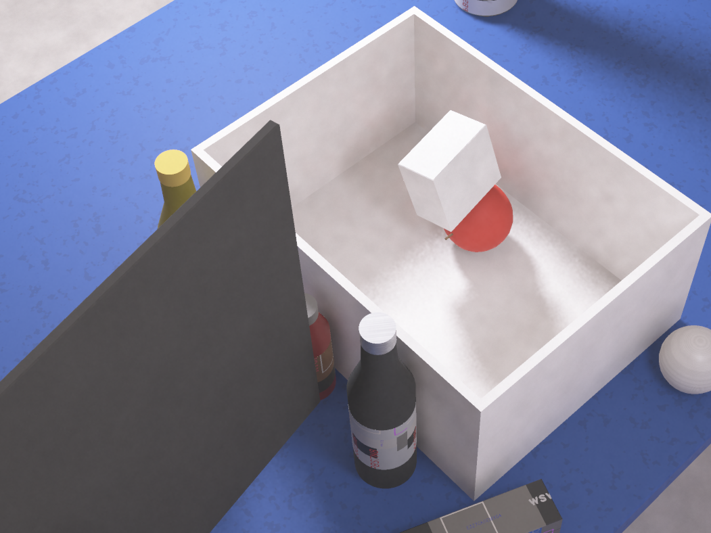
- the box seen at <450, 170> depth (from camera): 1126 mm.
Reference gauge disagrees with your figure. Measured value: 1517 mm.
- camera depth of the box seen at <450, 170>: 1517 mm.
